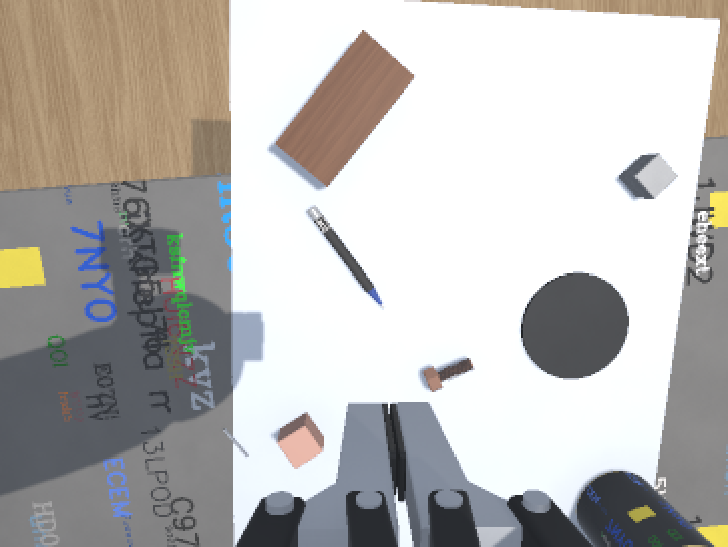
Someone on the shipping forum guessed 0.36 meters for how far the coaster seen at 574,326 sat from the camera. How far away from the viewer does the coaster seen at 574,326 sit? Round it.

Approximately 0.45 meters.

